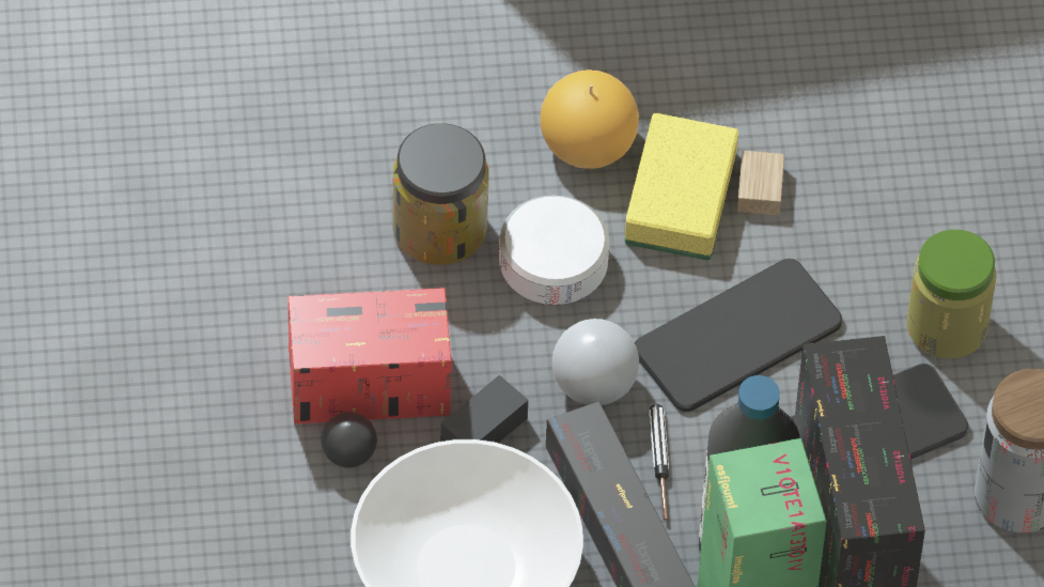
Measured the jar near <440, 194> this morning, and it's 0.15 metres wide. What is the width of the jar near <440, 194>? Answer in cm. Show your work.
True span = 15.0 cm (your figure)
No estimate is needed, so the answer is 15.0 cm.
